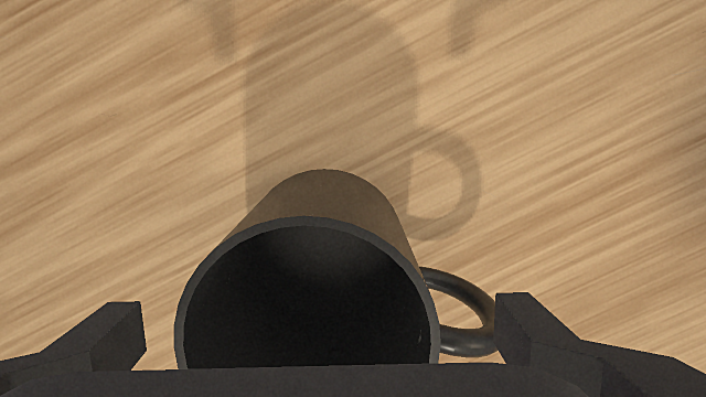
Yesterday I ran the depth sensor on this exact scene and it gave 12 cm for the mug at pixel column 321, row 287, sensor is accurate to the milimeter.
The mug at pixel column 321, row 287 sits 12 cm from the camera.
